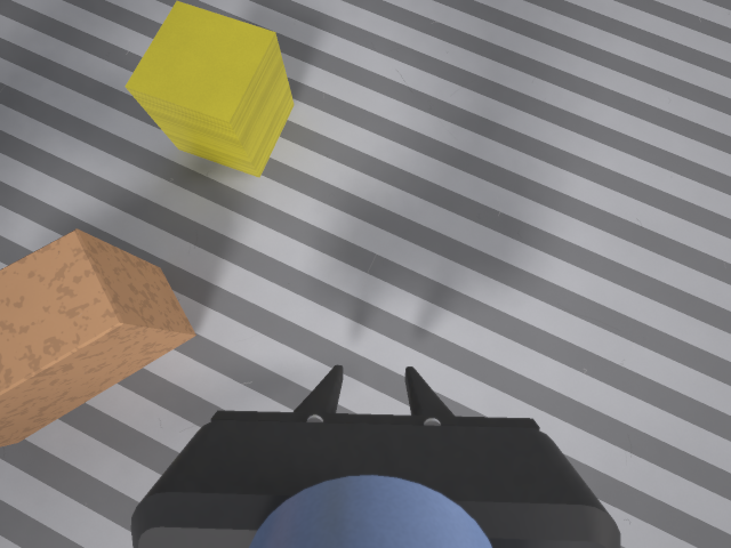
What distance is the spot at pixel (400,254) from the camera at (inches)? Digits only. 7.9
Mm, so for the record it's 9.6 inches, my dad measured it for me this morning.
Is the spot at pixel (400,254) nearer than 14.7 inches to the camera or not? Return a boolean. True
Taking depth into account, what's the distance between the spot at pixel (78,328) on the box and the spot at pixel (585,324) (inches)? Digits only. 10.6
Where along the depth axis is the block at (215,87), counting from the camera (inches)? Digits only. 7.9
